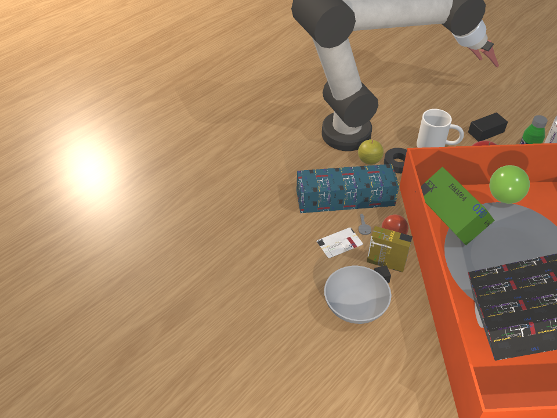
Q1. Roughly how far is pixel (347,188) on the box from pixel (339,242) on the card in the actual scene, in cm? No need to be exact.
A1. 12

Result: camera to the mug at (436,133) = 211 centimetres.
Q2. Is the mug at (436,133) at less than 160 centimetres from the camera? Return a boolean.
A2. False

